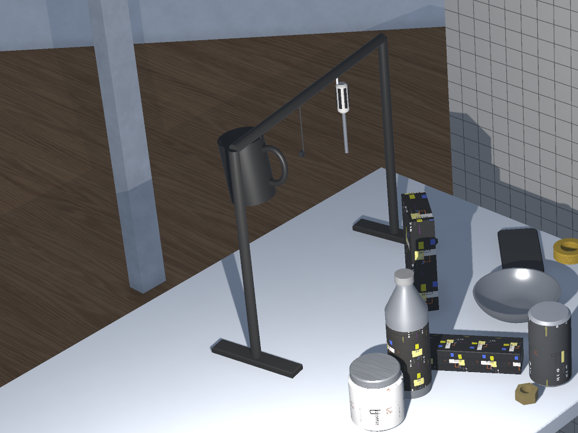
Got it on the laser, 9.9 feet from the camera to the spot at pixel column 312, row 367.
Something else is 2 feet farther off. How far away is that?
11.9 feet
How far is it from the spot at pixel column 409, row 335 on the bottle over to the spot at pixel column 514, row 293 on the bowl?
About 1.1 feet
